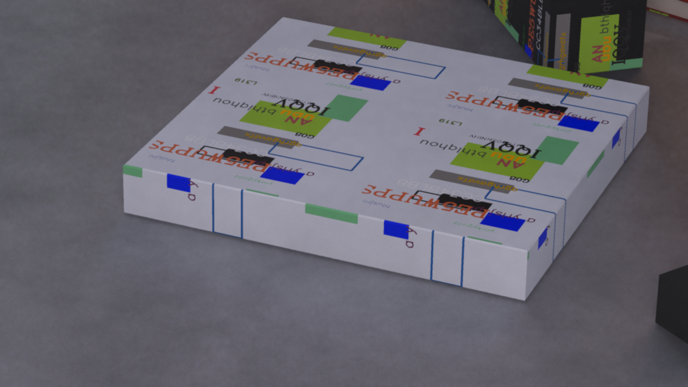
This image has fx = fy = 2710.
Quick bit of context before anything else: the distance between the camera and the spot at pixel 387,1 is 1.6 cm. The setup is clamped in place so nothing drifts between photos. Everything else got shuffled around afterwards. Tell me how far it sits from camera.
1.6 cm can't be right. It looks like about 1.63m.
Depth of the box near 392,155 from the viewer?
~1.39m
